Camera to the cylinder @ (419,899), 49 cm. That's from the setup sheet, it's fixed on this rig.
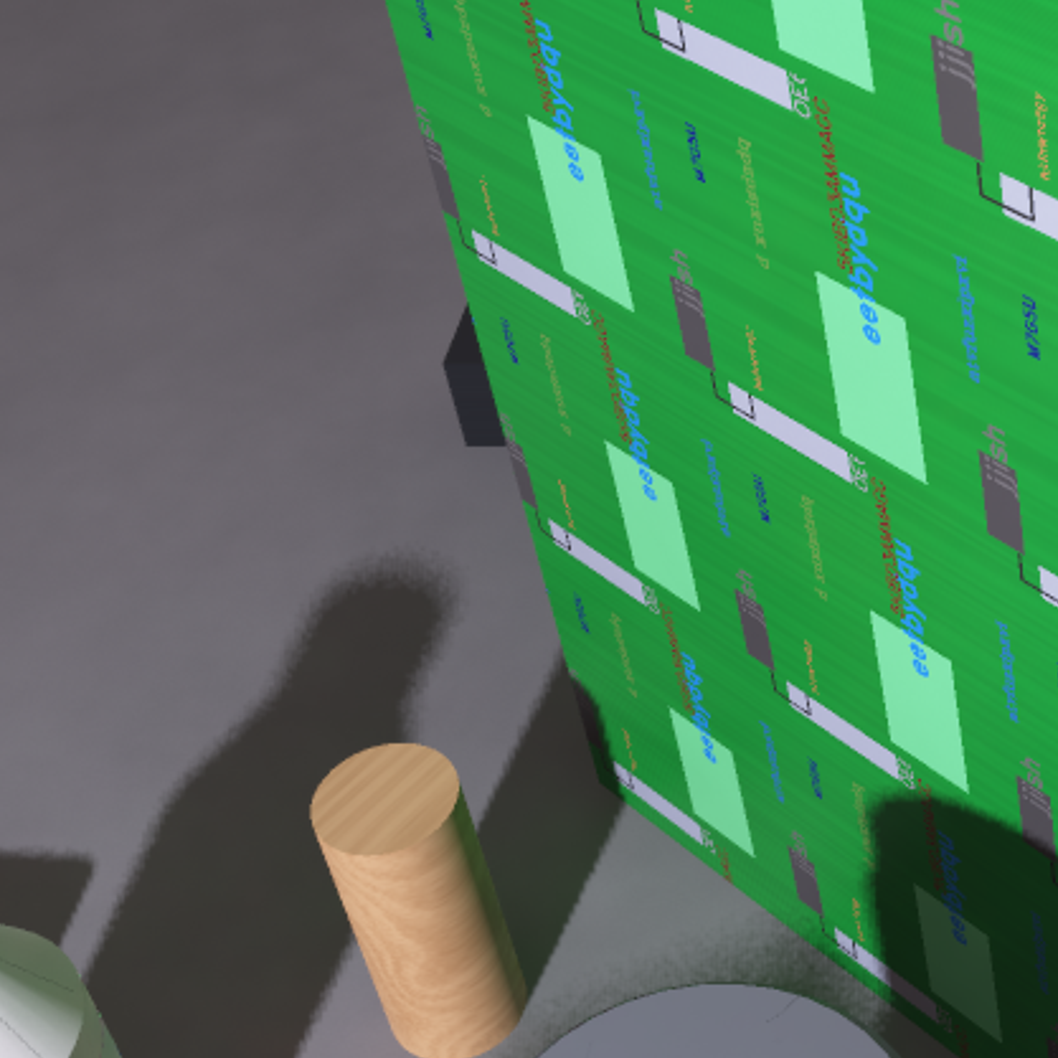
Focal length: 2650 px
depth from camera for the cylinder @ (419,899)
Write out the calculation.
Depth = 49.0 cm (your figure)
There's nothing to calculate: the depth is 49.0 cm.
